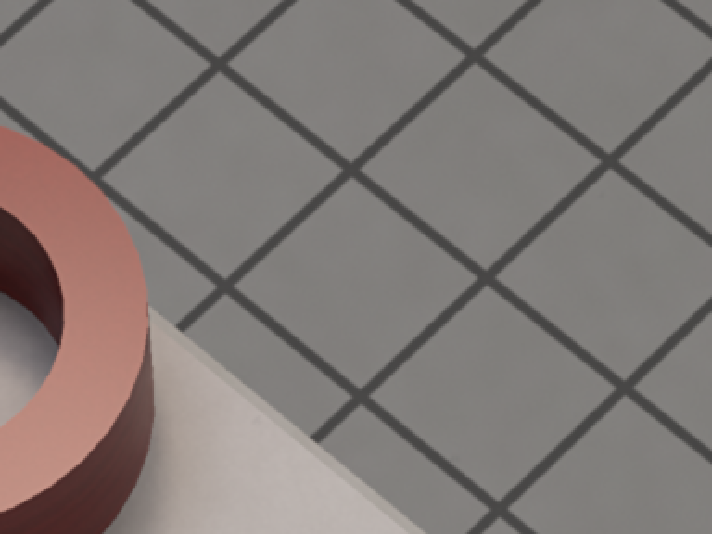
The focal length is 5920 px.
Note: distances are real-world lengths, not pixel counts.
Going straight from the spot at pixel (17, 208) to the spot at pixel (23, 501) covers 34 millimeters.
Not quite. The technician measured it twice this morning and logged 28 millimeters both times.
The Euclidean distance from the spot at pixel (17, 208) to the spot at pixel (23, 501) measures 28 millimeters.
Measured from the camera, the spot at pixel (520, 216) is 1299 millimeters away.
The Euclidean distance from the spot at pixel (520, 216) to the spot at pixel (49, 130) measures 106 millimeters.
